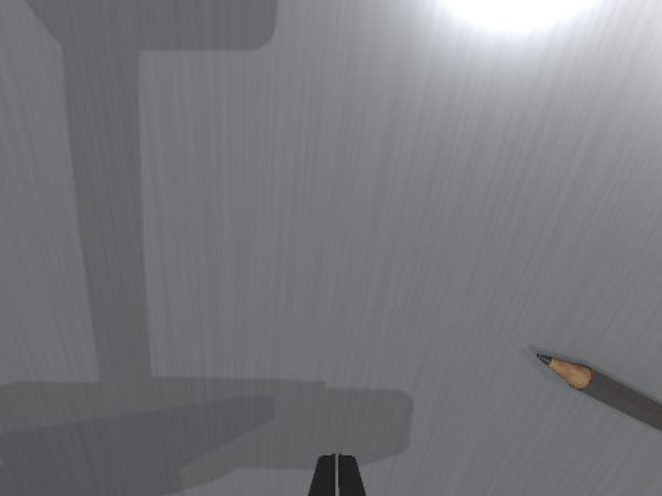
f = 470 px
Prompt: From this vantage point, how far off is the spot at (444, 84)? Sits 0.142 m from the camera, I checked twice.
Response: 0.142 m.

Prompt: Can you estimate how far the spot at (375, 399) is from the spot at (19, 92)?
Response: Approx. 0.18 m.

